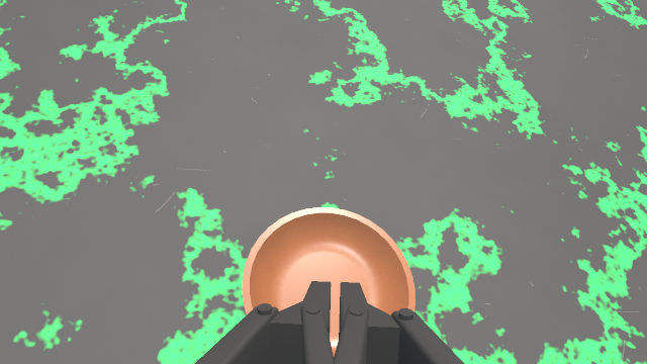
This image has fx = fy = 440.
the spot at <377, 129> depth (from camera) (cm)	25.9
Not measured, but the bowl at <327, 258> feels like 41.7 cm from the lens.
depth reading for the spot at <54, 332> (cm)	17.3
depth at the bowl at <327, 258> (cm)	20.5
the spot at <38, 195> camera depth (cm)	20.2
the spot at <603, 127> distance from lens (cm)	29.5
